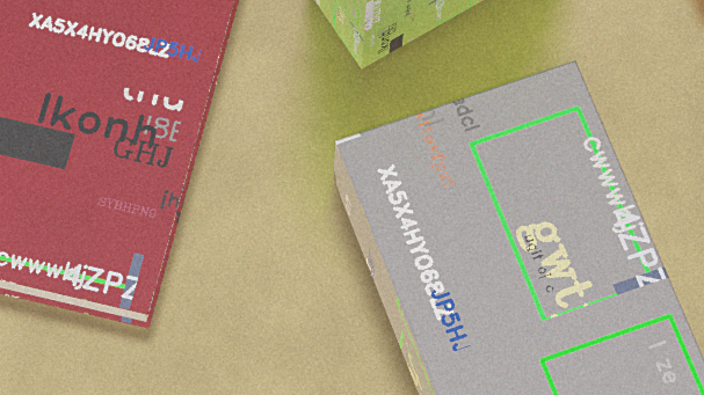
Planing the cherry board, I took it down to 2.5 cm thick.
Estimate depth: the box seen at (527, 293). approximately 114.4 cm
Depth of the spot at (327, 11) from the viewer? approximately 121.4 cm
